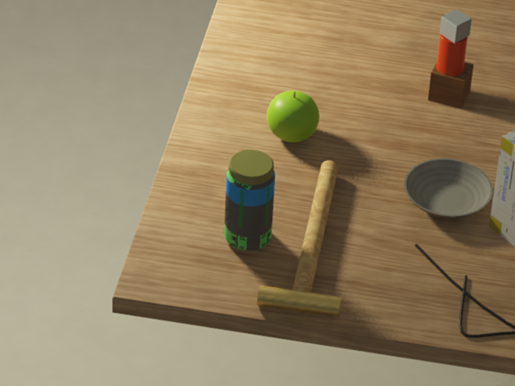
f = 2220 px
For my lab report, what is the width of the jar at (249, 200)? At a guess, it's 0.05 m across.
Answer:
About 0.06 m.
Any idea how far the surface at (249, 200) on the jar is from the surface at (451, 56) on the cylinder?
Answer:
About 0.46 m.
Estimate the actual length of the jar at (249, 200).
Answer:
About 0.14 m.
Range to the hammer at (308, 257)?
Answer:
About 3.01 m.
